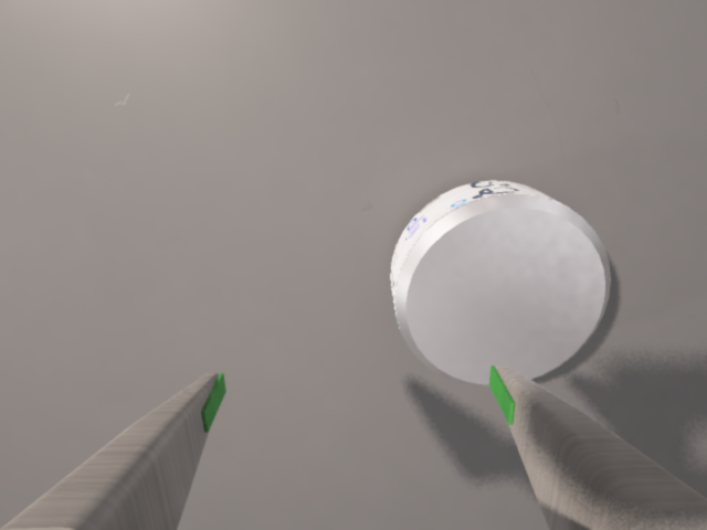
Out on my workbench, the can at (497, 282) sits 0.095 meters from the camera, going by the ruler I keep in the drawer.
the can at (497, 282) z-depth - 0.095 meters
